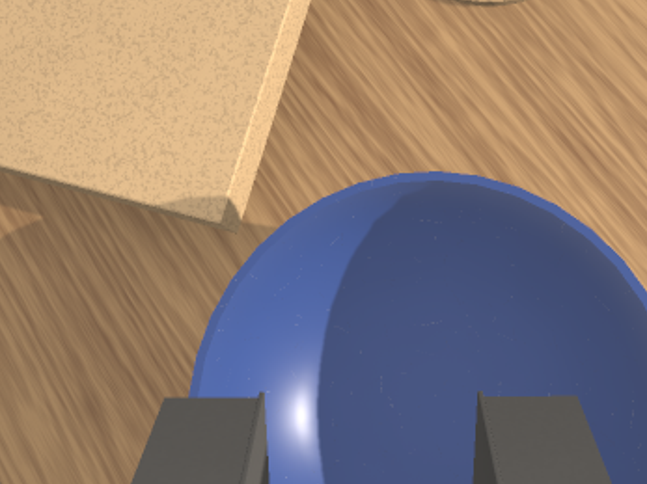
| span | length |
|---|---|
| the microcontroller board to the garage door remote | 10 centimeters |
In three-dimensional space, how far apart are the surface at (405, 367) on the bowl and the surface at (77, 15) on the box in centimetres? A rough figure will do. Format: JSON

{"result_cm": 19}

